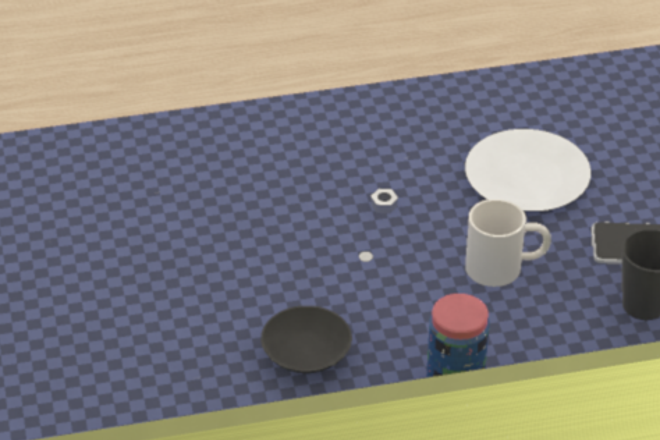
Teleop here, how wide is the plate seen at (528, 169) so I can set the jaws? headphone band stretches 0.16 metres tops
0.17 metres

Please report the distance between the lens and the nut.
2.5 metres

